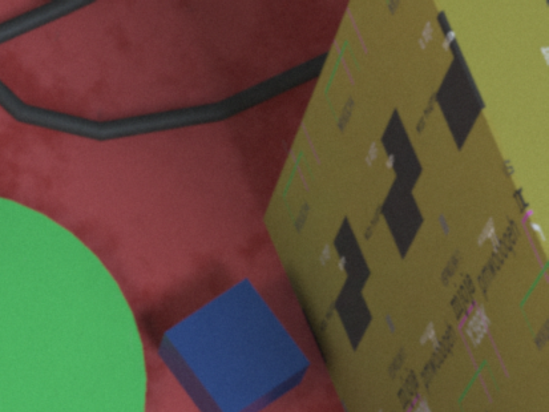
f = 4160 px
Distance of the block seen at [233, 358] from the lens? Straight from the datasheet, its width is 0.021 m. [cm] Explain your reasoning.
Real size = 2.1 cm (your figure)
Opposite edges: (187, 391), (280, 323)
Size in pixels = sqrt((280 - 187)^2 + (391 - 323)^2) = 115 px
Distance = focal length * real size / size in pixels = 4160 * 2.1 / 115 = 76.0 cm
